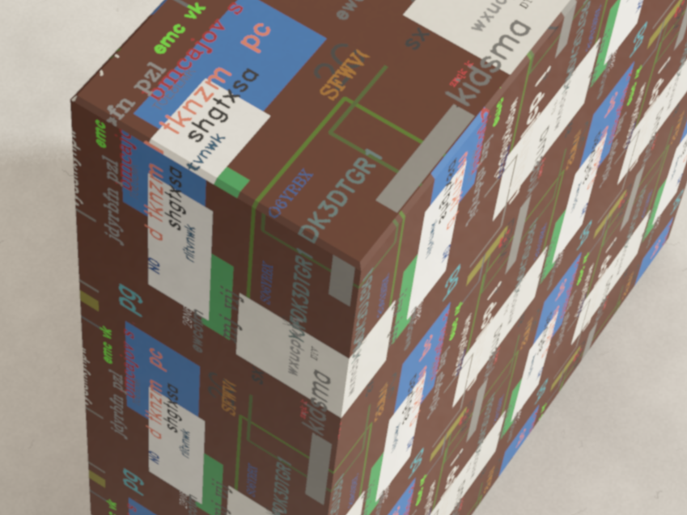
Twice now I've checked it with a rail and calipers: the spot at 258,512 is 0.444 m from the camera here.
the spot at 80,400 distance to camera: 0.58 m
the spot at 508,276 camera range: 0.459 m
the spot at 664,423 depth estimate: 0.588 m
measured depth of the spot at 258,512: 0.444 m
